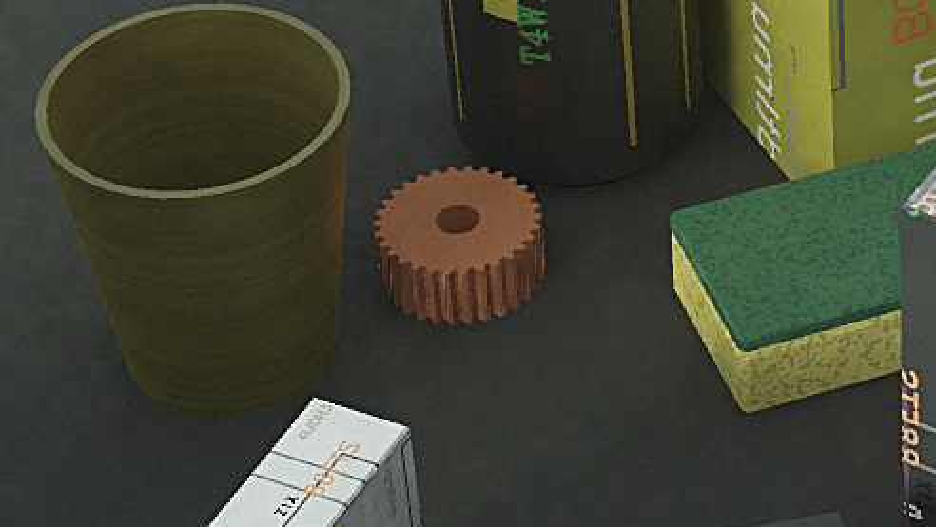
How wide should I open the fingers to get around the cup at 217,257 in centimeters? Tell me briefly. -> The cup at 217,257: about 8 cm.
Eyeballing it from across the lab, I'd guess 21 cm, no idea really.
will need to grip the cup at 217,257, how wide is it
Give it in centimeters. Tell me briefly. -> Looks like 8 cm.
